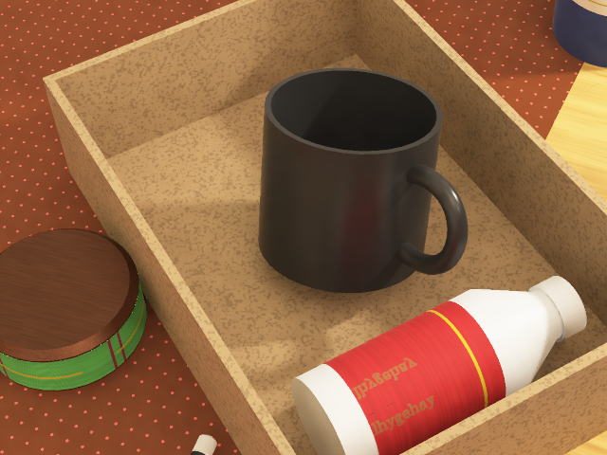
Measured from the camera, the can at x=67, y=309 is 0.598 m away.
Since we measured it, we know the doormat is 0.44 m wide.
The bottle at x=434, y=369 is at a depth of 0.54 m.
